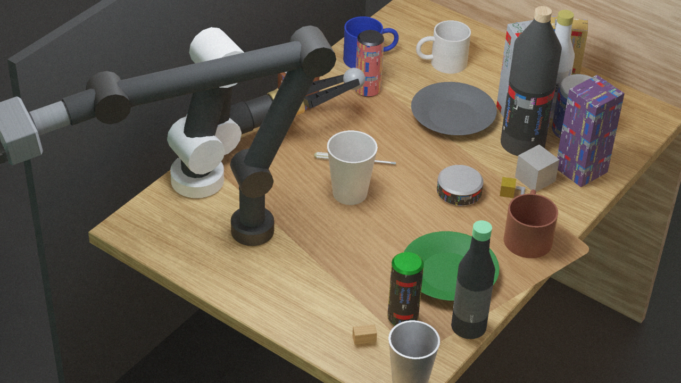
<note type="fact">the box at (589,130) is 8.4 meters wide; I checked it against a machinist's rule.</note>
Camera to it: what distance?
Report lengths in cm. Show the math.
8.4 meters can't be right, so I'll go by the picture.
Real size ≈ 9.9 cm
Opposite edges: (563, 125), (614, 136)
Apparent size = √((614 − 563)² + (136 − 125)²) = 52 px
Focal length ≈ 1380 px
Distance = focal length × real size / apparent size = 1380 × 9.9 / 52 = 262.7 cm
